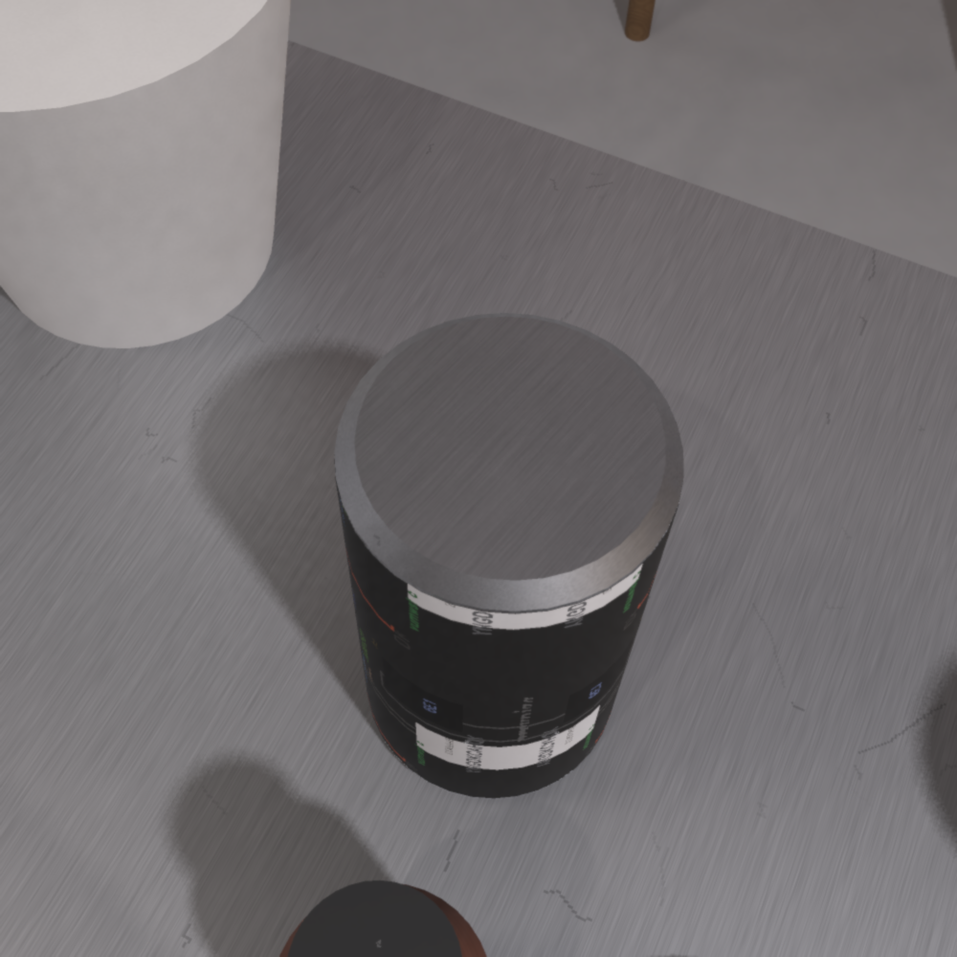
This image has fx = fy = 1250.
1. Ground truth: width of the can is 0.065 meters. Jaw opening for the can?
0.065 meters
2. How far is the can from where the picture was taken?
about 0.222 meters
